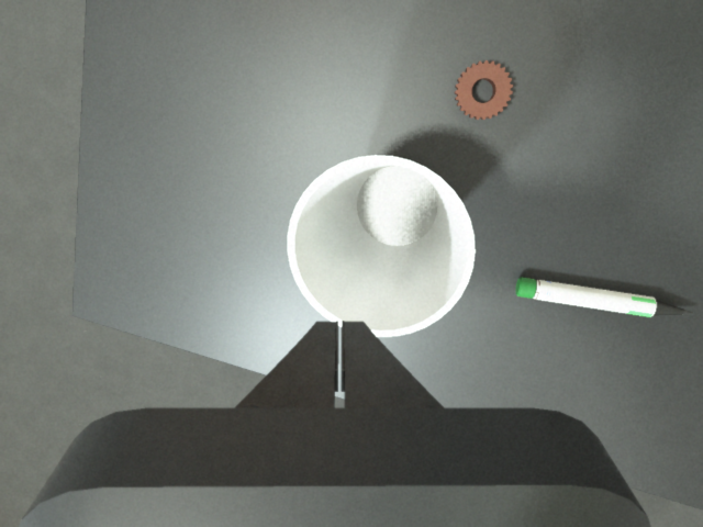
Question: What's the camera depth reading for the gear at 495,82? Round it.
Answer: The camera is 11 inches from the gear at 495,82.

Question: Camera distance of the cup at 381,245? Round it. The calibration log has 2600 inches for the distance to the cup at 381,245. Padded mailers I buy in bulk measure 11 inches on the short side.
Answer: Roughly 13 inches. The 2600 inches figure must have the wrong number or unit.

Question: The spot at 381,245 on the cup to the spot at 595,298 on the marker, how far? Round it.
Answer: About 5 inches, straight-line.

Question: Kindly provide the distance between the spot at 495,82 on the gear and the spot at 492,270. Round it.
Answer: I'd say 5 inches.

